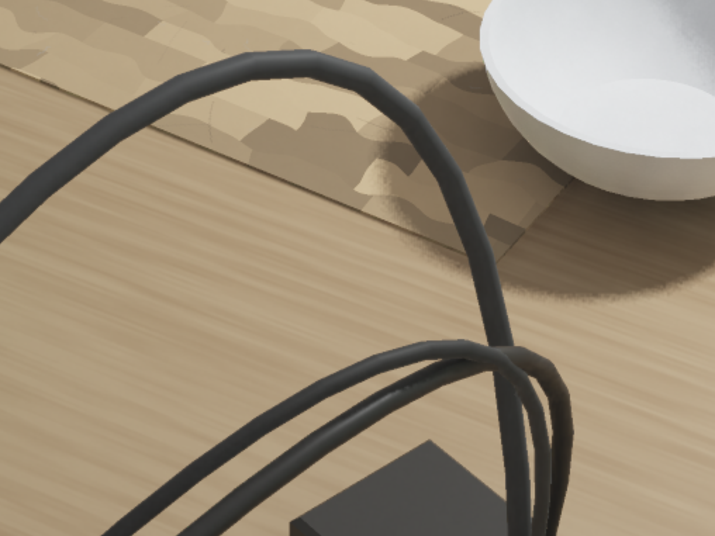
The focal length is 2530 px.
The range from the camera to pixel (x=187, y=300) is 30.9 inches.
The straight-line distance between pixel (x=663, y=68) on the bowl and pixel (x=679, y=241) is 3.3 inches.
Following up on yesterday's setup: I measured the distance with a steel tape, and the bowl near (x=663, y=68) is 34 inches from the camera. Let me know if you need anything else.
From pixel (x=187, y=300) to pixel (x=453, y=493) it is 5.4 inches.
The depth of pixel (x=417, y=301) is 30.7 inches.
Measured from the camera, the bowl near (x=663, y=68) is 34 inches away.
